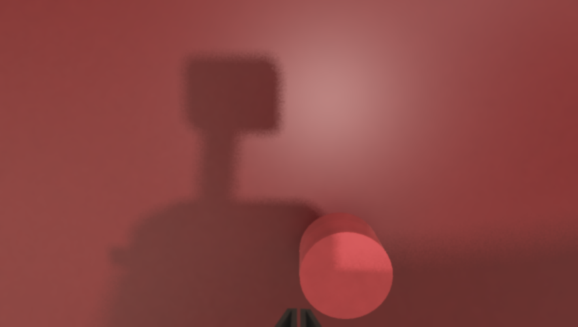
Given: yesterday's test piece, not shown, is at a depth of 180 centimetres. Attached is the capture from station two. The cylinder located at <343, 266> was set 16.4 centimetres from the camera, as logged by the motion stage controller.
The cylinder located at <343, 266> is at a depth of 16.4 centimetres.
